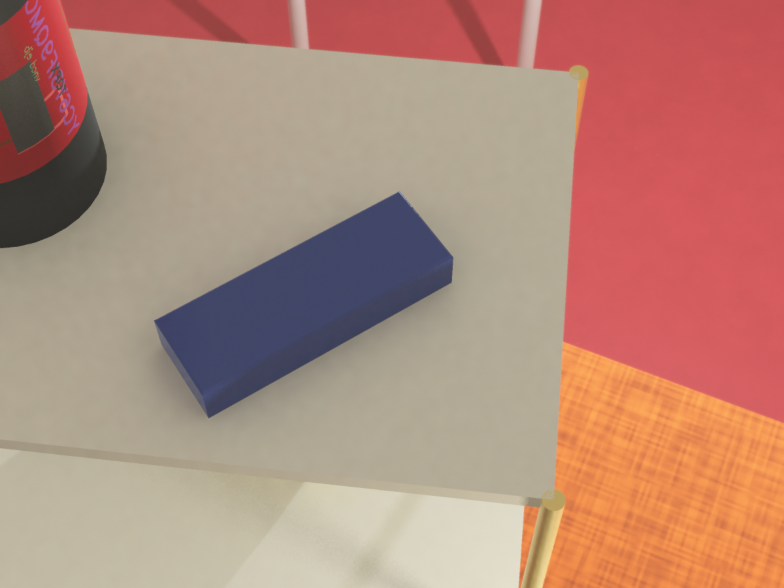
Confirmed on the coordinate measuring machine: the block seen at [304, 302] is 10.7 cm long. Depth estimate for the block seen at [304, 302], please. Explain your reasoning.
True size ~ 10.7 cm (from the question)
Edges: (178, 371), (430, 230)
Size in pixels = sqrt((430 - 178)**2 + (371 - 230)**2) = 289 px
Focal length ~ 1290 px
Depth = focal length * true size / size in pixels = 1290 * 10.7 / 289 = 47.8 cm
